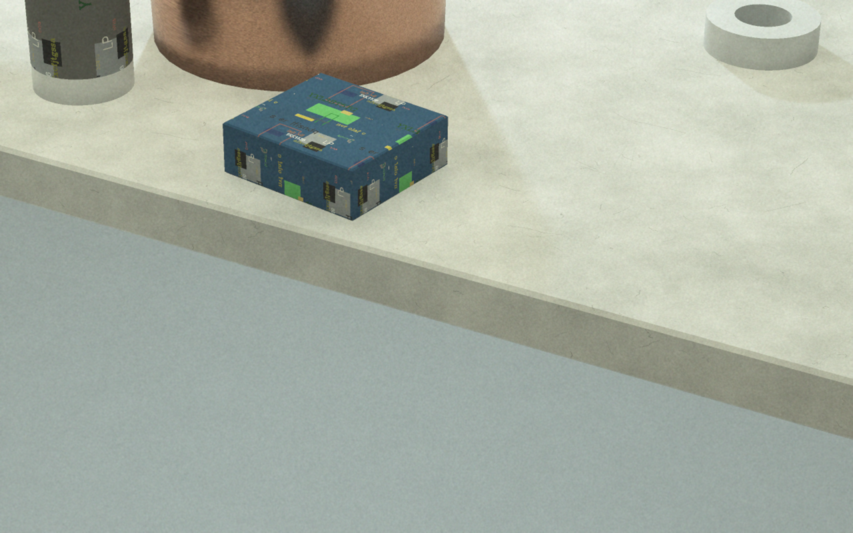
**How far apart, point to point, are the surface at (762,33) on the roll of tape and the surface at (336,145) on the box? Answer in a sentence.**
As the crow flies, the surface at (762,33) on the roll of tape to the surface at (336,145) on the box is 10.9 inches.

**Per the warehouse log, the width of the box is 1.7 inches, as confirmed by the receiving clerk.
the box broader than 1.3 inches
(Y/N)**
Y

